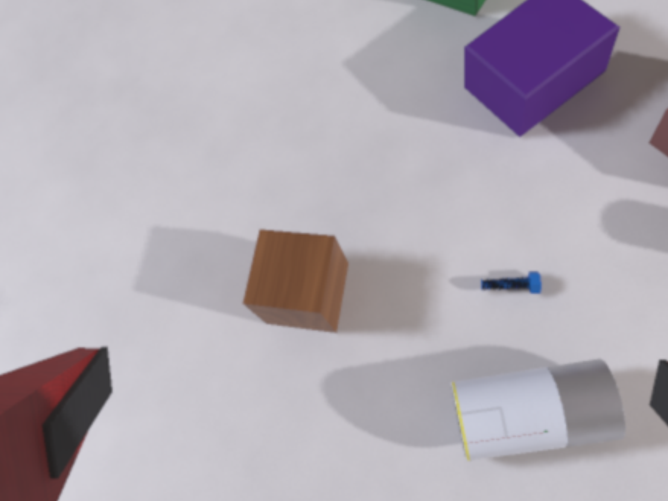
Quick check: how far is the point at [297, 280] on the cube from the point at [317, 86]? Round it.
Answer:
4 inches
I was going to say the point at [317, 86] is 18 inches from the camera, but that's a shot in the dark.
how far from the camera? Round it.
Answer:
11 inches
